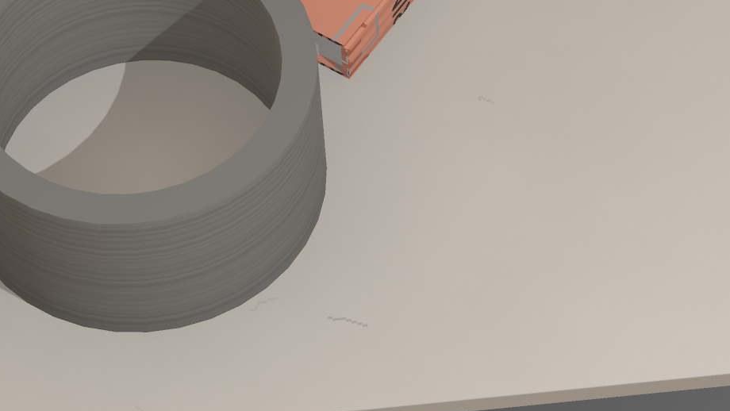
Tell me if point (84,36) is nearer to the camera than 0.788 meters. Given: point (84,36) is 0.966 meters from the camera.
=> no
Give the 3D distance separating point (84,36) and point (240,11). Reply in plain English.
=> I get 0.046 meters.
